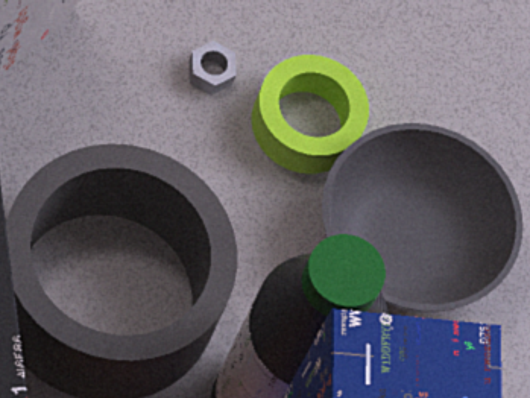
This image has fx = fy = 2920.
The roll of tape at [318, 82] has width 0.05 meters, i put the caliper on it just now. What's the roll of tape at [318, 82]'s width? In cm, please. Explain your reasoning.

Actual size = 5.0 cm (as stated)
So the width is 5.0 cm.
